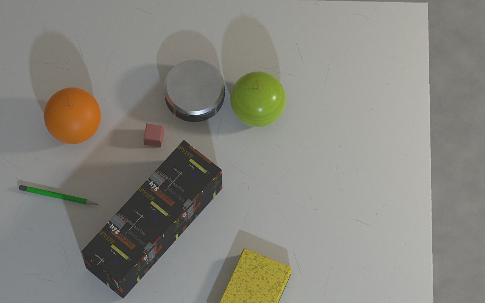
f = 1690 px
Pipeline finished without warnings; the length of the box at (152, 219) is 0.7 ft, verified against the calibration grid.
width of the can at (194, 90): 0.3 ft
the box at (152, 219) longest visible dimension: 0.7 ft
